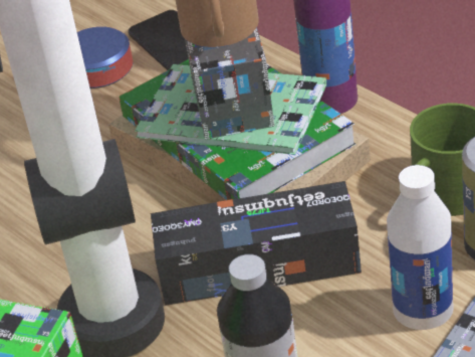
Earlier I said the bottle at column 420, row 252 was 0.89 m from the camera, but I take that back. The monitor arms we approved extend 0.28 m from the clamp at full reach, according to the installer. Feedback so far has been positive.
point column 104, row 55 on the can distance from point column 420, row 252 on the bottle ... 0.56 m
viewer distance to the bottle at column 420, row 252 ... 1.28 m
